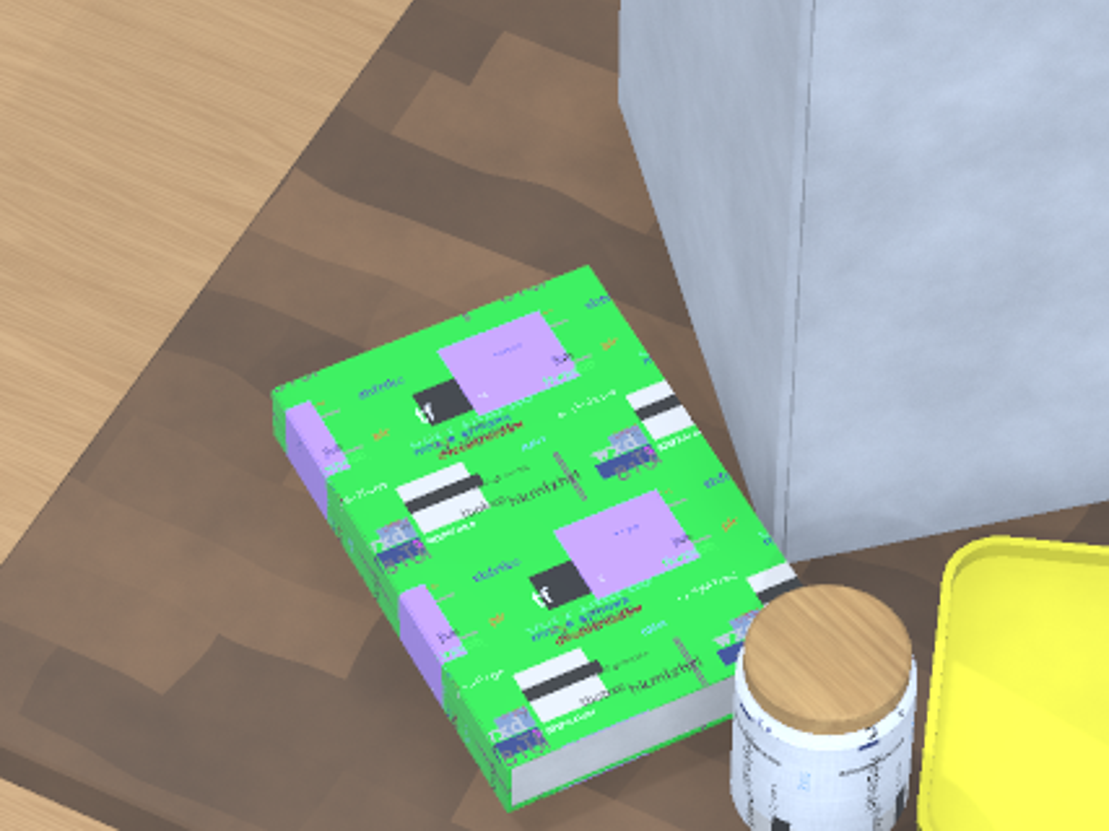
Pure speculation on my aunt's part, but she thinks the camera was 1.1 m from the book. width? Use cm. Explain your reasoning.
Distance ≈ 295.8 cm
Edge pixels: (390, 623), (699, 432)
Size in pixels = sqrt((699 - 390)^2 + (623 - 432)^2) = 363 px
Focal length ≈ 6370 px
Physical size = distance * size in pixels / focal length = 295.8 * 363 / 6370 = 16.9 cm
